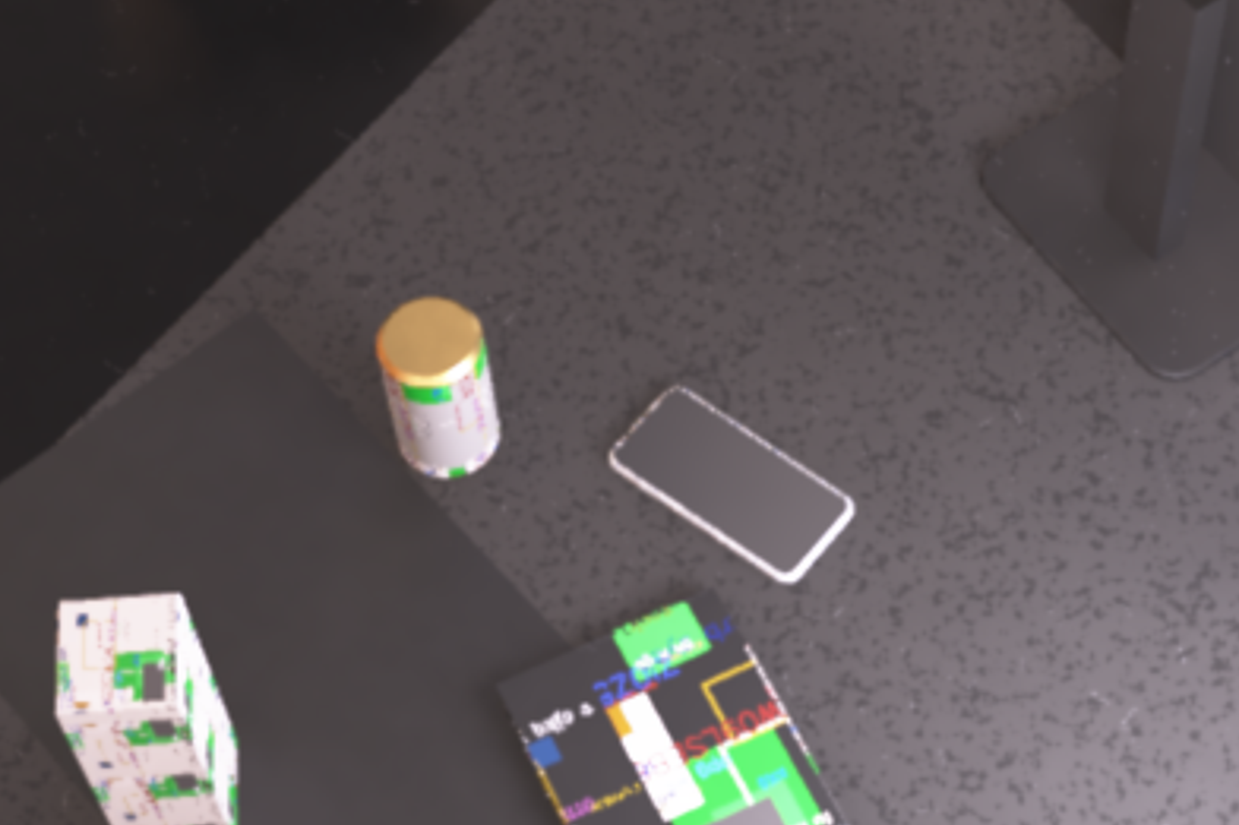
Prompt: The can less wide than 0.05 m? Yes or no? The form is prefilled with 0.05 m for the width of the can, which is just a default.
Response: No.

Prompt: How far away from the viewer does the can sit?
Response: 1.97 m.

